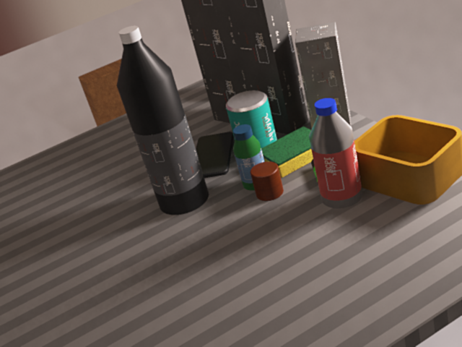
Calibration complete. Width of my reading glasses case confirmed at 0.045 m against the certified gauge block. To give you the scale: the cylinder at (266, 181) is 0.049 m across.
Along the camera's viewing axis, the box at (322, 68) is 1.288 m out.
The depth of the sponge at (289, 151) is 1.284 m.
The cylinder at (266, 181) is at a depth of 1.198 m.
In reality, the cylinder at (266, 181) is 0.049 m wide.
